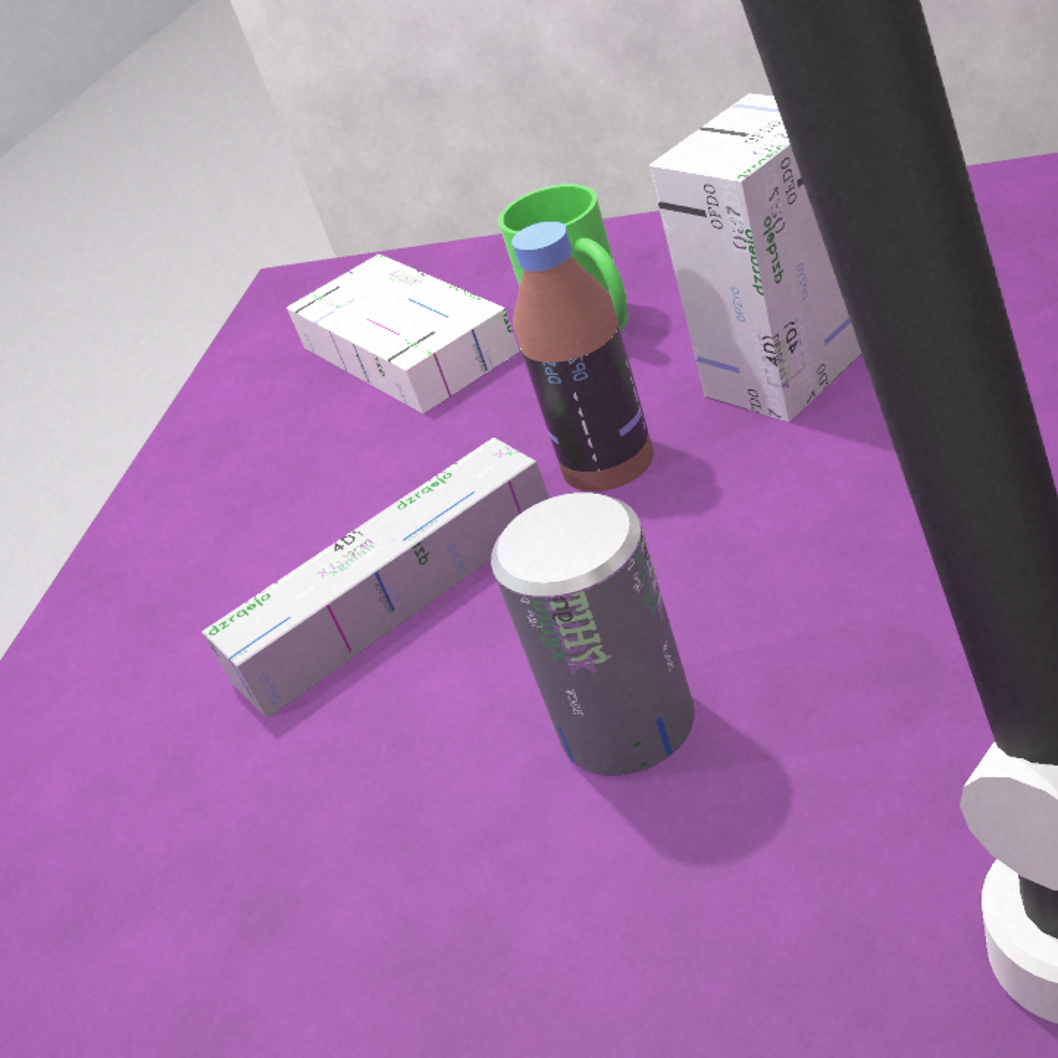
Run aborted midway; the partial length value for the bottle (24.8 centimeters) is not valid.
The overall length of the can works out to 13.2 centimeters.
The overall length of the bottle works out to 15.9 centimeters.
